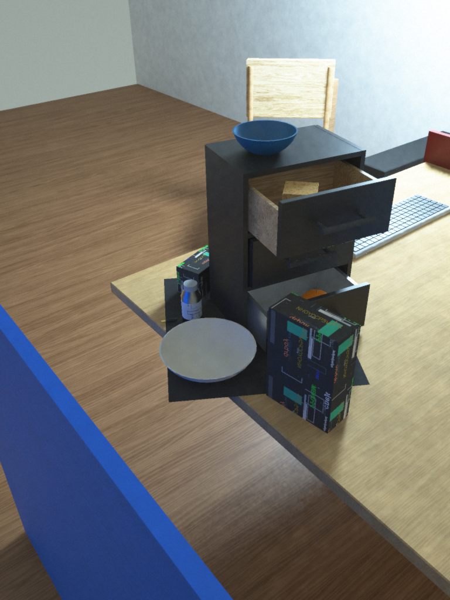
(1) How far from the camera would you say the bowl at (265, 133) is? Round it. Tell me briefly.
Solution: Maybe 115 cm.
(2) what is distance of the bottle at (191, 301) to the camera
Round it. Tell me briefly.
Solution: I'd estimate 124 cm.
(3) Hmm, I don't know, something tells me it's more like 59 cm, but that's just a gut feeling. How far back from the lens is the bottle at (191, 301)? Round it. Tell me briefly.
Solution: About 124 cm.
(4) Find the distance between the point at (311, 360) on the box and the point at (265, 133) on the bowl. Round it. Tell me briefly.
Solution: My estimate is 47 cm.
